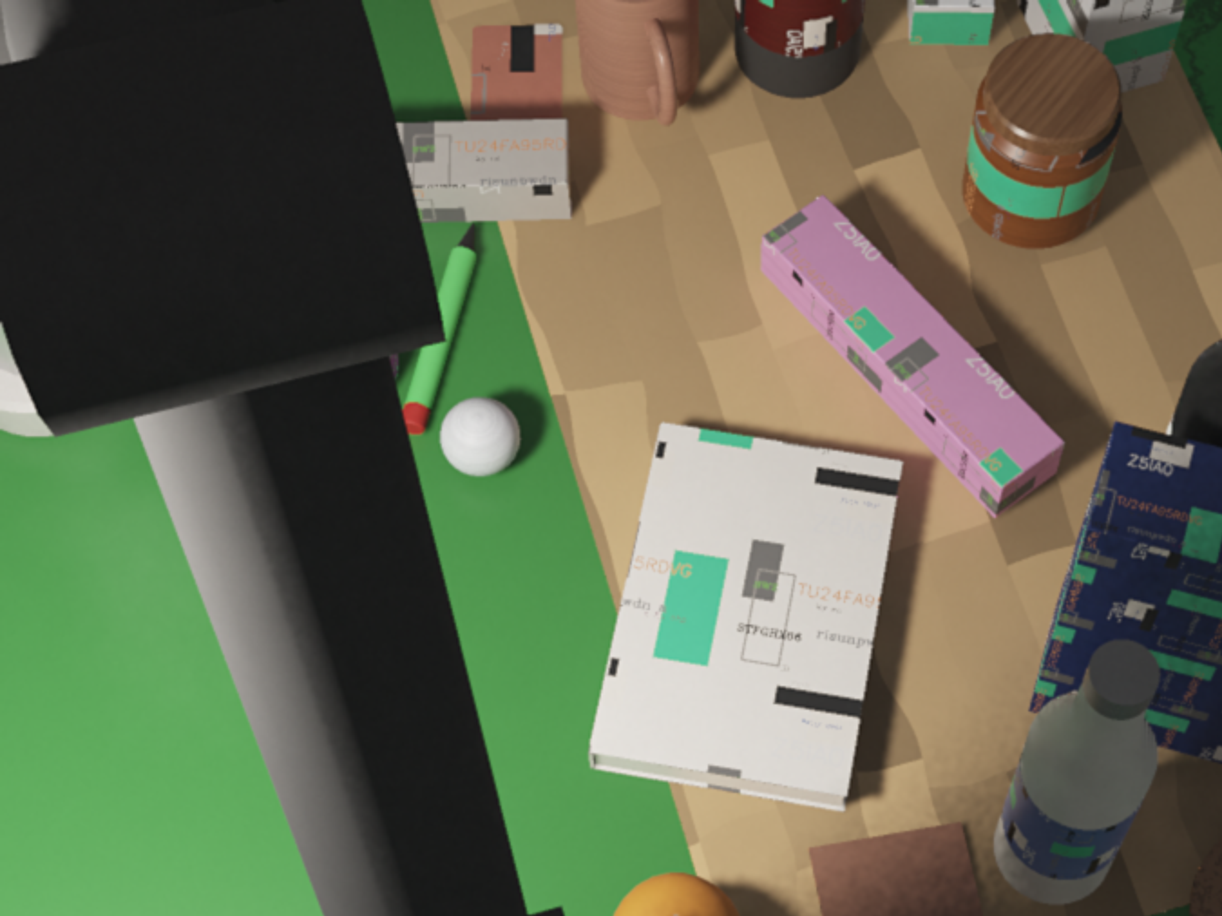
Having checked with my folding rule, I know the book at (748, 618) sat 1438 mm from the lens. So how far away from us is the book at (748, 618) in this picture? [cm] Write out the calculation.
Distance ≈ 143.8 cm, as given
Answer: 143.8 cm
